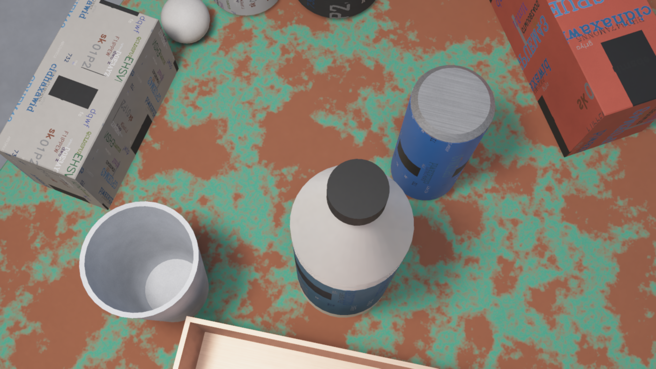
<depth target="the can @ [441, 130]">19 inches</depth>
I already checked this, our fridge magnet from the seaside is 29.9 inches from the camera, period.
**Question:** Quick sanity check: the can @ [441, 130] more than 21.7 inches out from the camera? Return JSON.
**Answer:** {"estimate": false}

